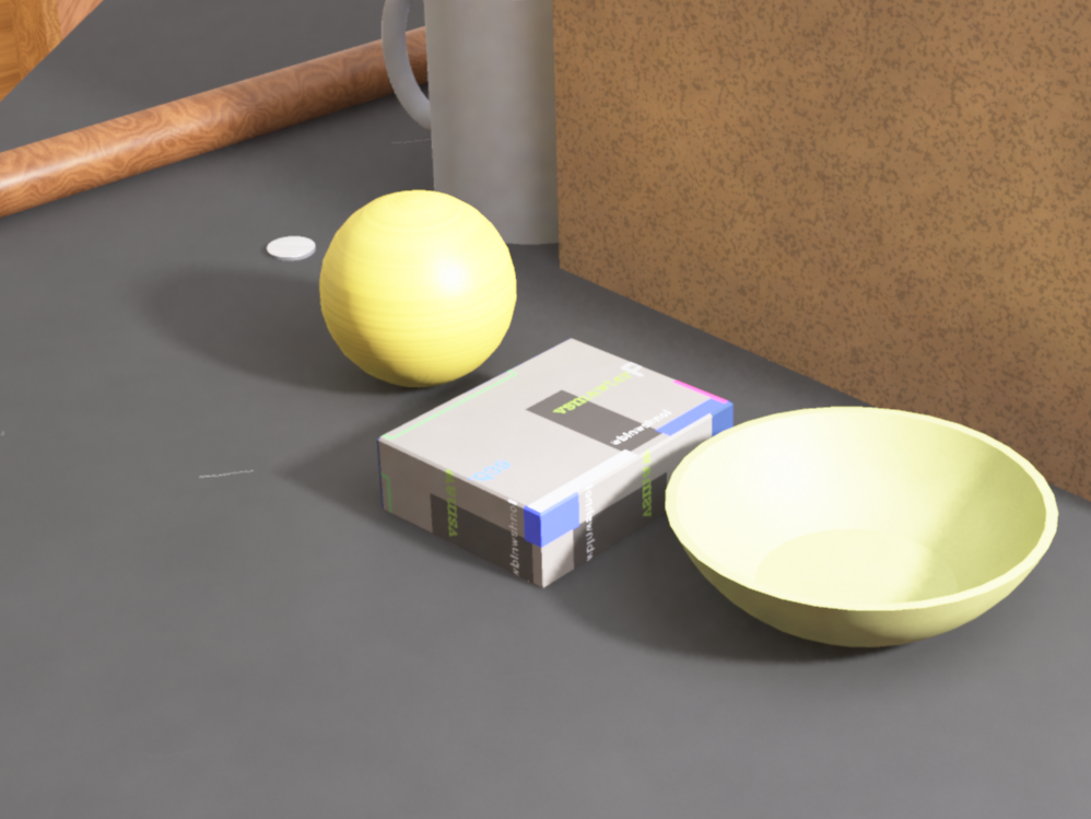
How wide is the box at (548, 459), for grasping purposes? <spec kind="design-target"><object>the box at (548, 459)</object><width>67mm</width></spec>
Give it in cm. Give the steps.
Depth ≈ 70.2 cm
Edges: (426, 530), (698, 389)
Size in pixels = sqrt((698 - 426)^2 + (530 - 389)^2) = 306 px
Focal length ≈ 2250 px
Real size = depth * size in pixels / focal length = 70.2 * 306 / 2250 = 9.5 cm
